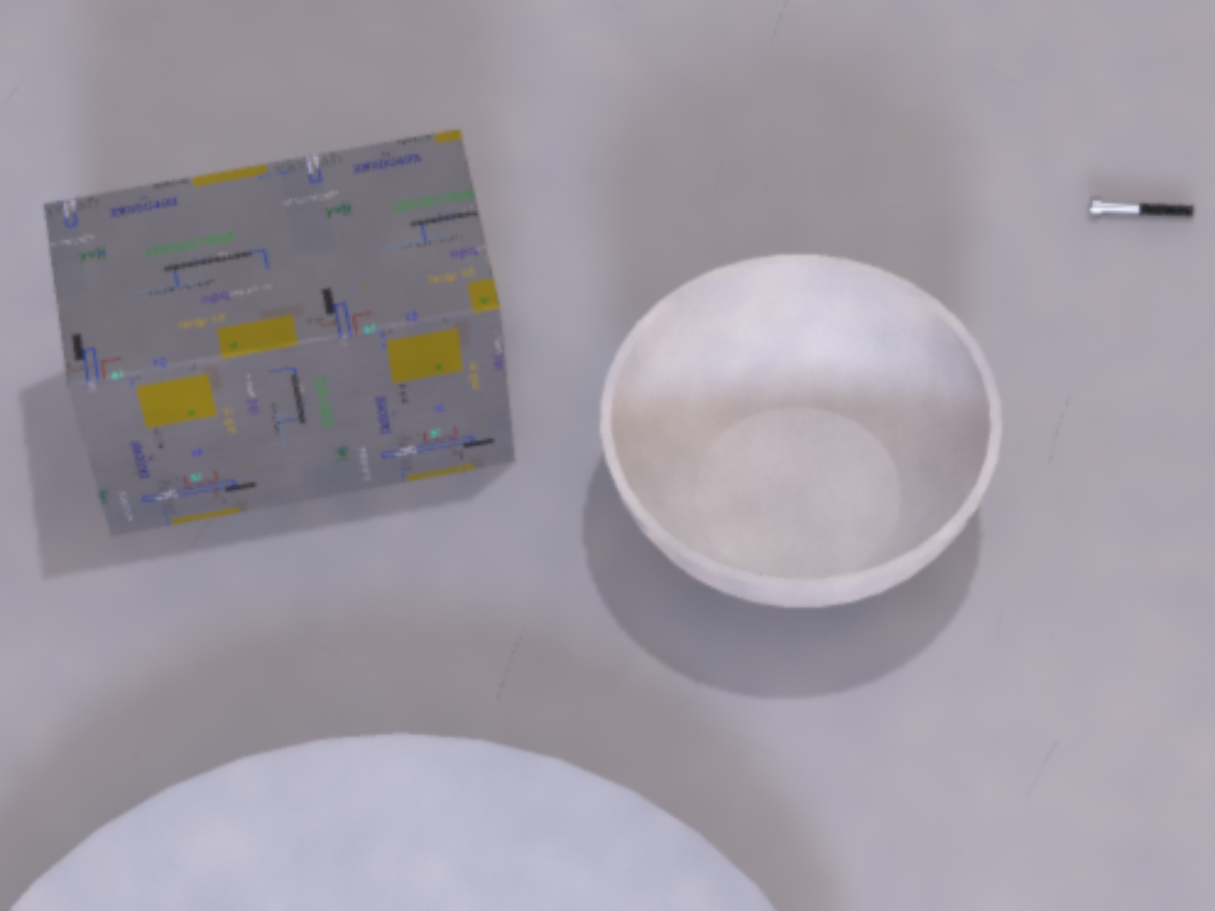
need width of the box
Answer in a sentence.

Edge to edge, the box spans 11.8 cm.

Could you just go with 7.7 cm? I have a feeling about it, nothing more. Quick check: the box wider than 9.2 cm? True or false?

True

